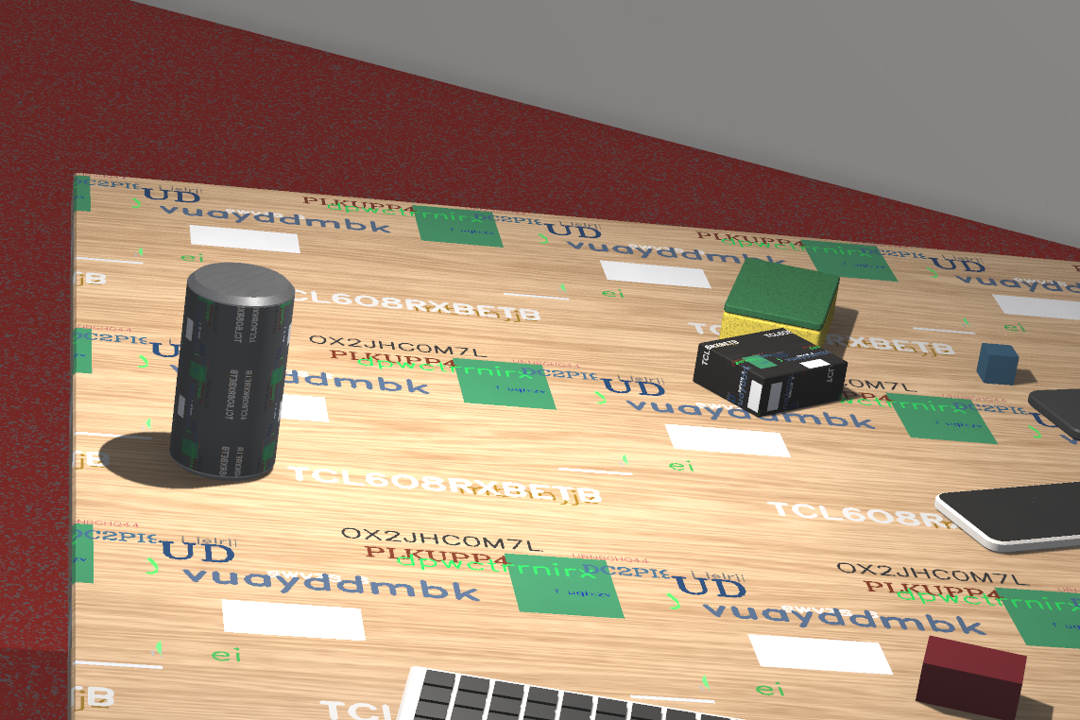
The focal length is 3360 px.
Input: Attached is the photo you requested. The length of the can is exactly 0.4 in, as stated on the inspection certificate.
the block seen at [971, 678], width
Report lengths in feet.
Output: I'd estimate 0.2 feet.
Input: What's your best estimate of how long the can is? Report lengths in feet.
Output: That 0.4 in doesn't fit this picture. I'd estimate 0.4 feet.
